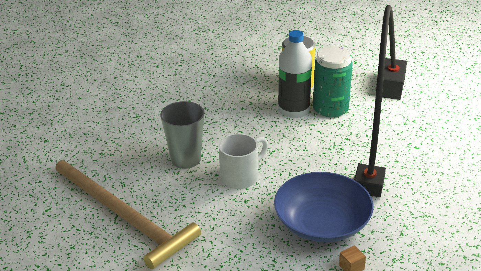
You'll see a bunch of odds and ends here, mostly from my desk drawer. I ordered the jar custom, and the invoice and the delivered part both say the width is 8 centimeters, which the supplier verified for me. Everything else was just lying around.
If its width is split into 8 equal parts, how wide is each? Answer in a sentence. That comes to 1 centimeter.
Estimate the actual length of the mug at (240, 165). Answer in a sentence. Along its longest axis, the mug at (240, 165) measures 11 centimeters.
